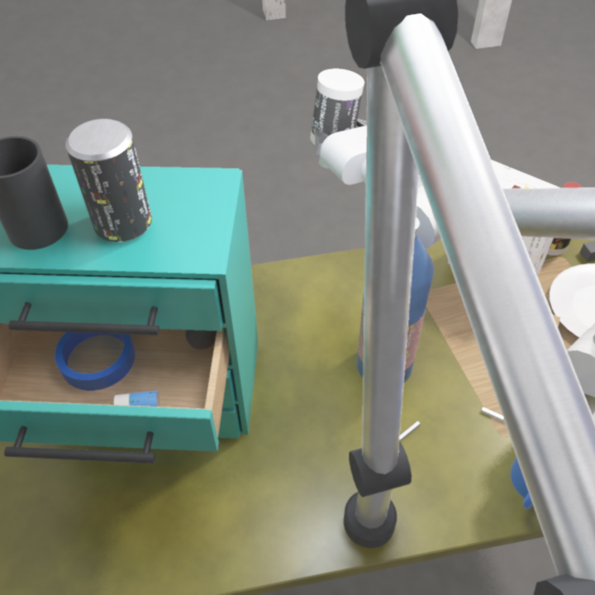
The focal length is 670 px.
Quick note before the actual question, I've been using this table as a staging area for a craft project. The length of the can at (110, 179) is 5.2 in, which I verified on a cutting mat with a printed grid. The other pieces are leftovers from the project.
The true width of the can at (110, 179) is 2.5 in.
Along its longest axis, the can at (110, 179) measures 5.2 in.
